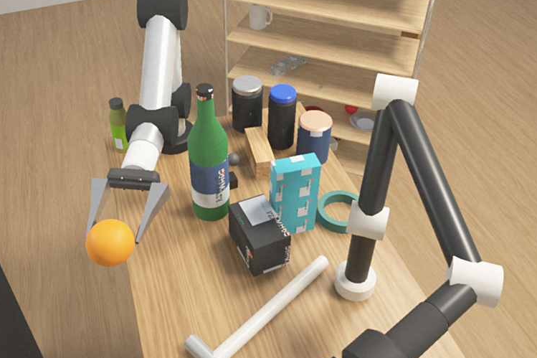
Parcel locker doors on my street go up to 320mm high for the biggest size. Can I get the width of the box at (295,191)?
93mm.
